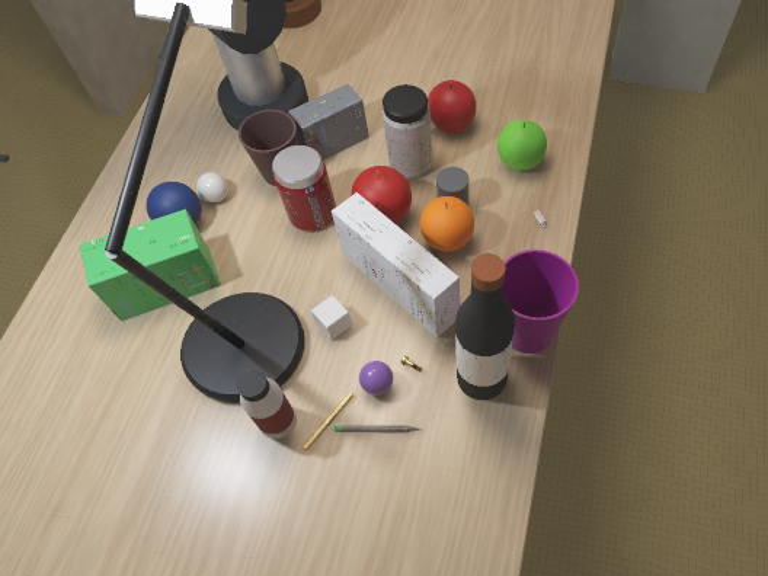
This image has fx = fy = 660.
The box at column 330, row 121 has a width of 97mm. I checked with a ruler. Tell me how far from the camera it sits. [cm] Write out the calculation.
Physical span = 9.7 cm, as given
Edge pixels: (299, 138), (362, 109)
Apparent span = √((362 − 299)² + (138 − 109)²) = 69 px
Depth = focal length × physical span ÷ apparent span = 660 × 9.7 ÷ 69 = 92.8 cm
